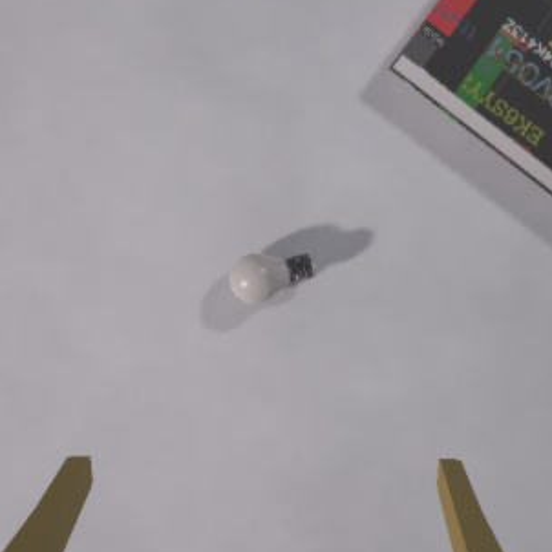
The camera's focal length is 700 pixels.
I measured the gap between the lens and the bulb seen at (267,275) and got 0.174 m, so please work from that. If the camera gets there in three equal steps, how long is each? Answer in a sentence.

That comes to 0.058 m.

